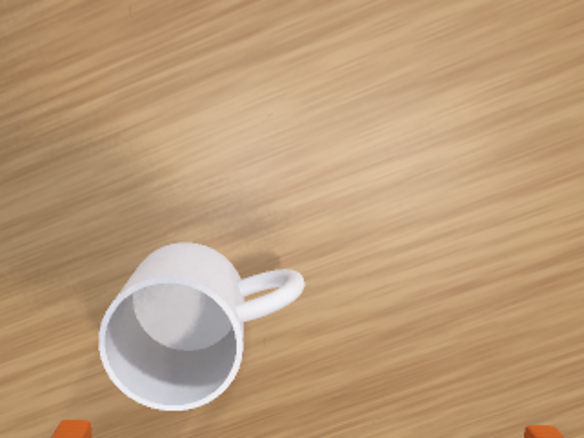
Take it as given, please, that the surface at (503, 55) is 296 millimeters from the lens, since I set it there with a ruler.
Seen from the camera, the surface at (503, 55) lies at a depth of 296 millimeters.
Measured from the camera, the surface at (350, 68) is 292 millimeters away.
